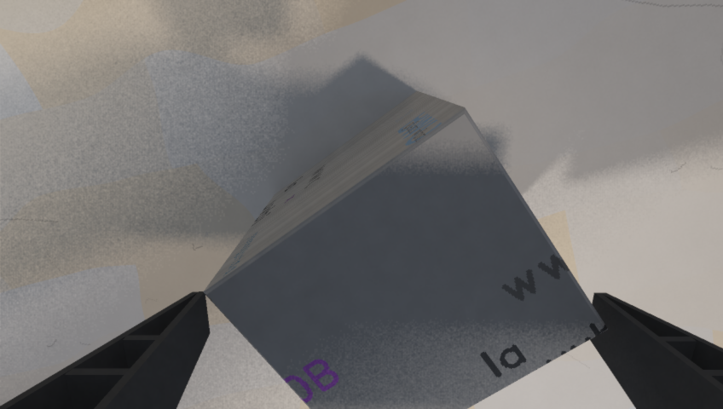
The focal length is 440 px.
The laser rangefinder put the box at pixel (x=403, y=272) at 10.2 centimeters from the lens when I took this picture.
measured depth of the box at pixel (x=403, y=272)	10.2 centimeters
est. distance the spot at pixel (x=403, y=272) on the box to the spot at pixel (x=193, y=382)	16.4 centimeters
